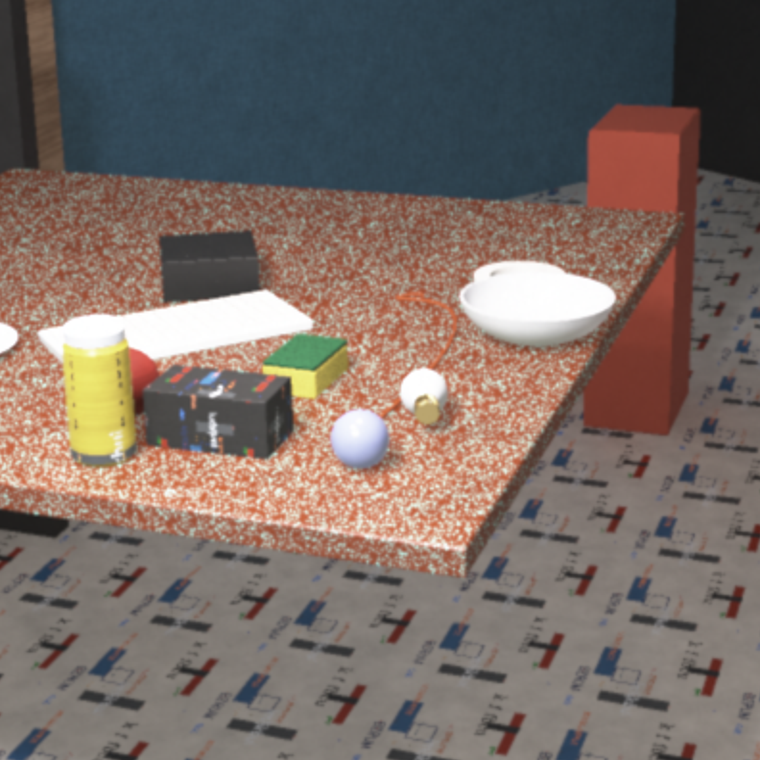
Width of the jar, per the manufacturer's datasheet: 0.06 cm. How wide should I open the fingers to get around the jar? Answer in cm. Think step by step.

0.06 cm can't be right, so I'll go by the picture.
Distance from the camera ≈ 168.2 cm
Opposite edges: (65, 394), (130, 388)
Size in pixels = √((130 − 65)² + (394 − 388)²) = 65 px
Focal length ≈ 1720 px
Physical size = distance from the camera × size in pixels ÷ focal length = 168.2 × 65 ÷ 1720 = 6.4 cm
